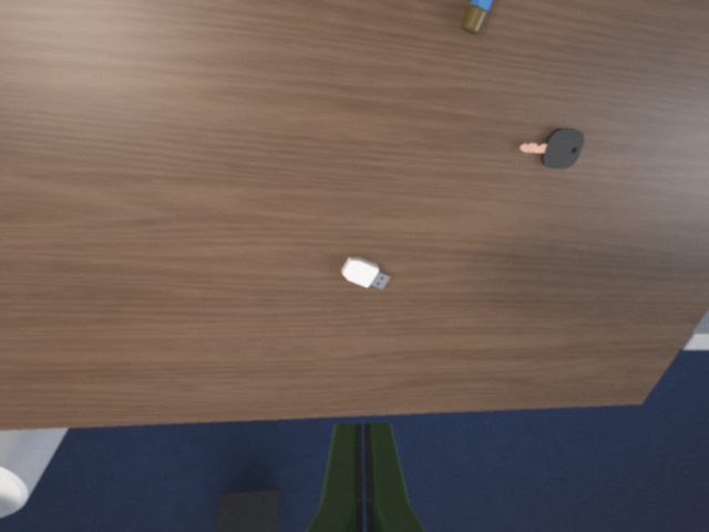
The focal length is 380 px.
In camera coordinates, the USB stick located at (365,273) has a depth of 27.4 cm.
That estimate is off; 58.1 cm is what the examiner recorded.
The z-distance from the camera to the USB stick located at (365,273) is 58.1 cm.
